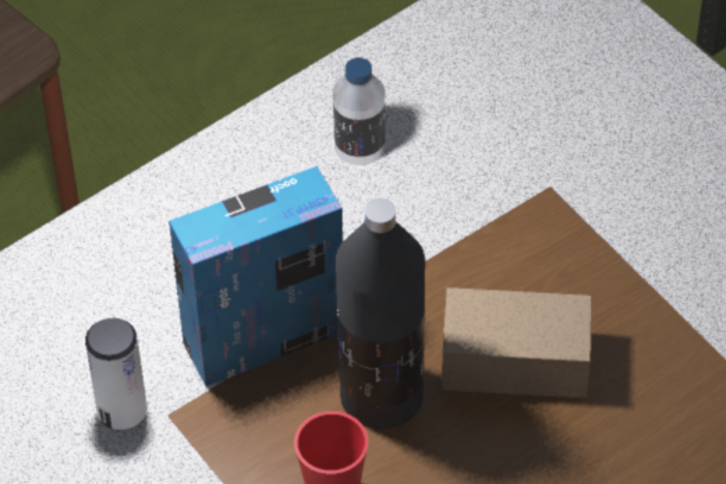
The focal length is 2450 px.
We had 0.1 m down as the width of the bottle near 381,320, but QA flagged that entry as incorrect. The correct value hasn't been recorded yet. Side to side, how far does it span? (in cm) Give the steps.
Depth ≈ 242.0 cm
Opposite edges: (337, 313), (424, 313)
Span in the image = 424 - 337 = 87 px
True span = depth × span in the image / focal length = 242.0 × 87 / 2450 = 8.6 cm
